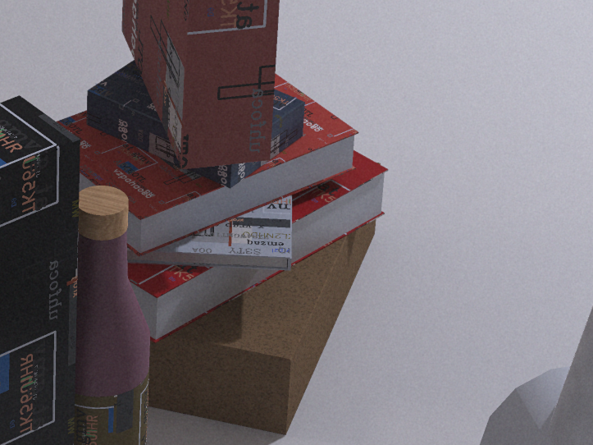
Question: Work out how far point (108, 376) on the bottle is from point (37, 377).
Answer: I'd say 0.05 meters.

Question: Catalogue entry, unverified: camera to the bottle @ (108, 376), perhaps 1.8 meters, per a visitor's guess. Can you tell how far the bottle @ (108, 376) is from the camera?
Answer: I'd say 1.88 meters.

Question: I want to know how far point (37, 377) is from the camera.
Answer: 1.84 meters.

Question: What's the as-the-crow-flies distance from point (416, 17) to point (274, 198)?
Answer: ~0.44 meters

